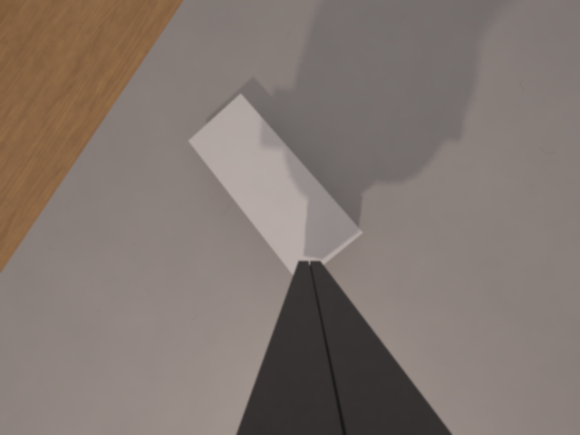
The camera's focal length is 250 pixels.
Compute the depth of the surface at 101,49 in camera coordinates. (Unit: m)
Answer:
About 1.149m.
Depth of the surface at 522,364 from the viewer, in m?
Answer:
Approximately 0.153m.
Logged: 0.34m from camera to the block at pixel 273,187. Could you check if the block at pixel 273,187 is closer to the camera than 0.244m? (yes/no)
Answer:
No
